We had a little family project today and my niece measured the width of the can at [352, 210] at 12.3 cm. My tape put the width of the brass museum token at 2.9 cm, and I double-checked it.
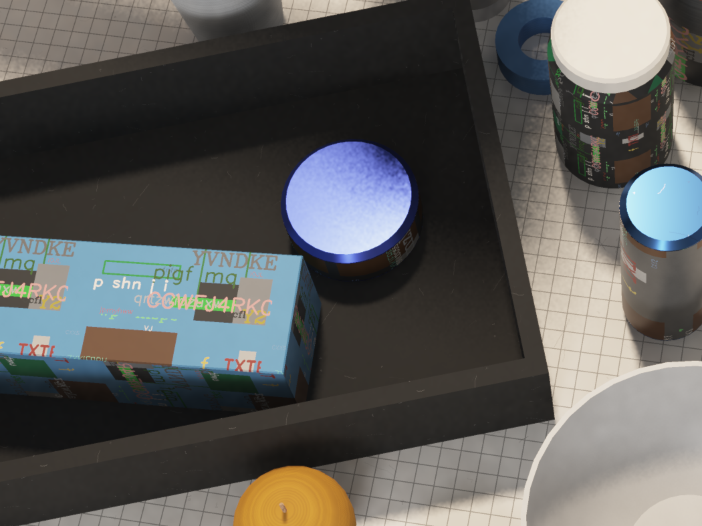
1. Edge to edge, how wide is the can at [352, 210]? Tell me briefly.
It's 12.3 cm.
